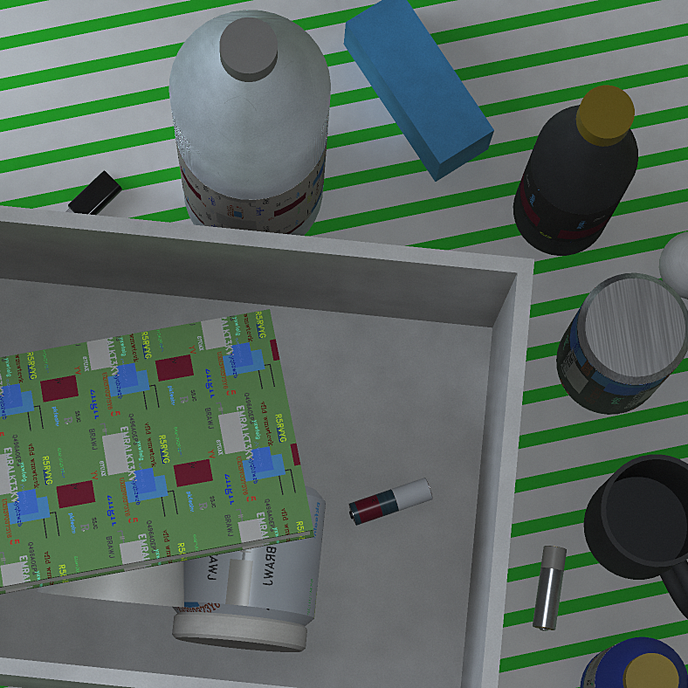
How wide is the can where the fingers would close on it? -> Somewhere near 0.06 m.
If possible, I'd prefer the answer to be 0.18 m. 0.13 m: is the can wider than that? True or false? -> False.
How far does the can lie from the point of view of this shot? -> The camera is 1.49 m from the can.
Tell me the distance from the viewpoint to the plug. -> Close to 1.62 m.
